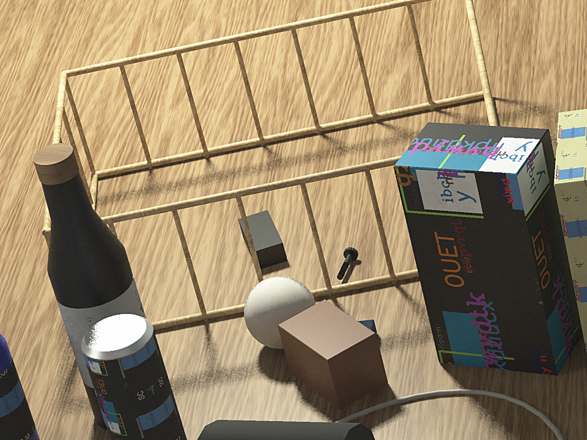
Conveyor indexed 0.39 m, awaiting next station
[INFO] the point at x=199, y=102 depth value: 2.33 m
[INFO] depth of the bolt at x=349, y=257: 2.03 m
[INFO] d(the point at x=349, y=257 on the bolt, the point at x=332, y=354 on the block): 0.19 m
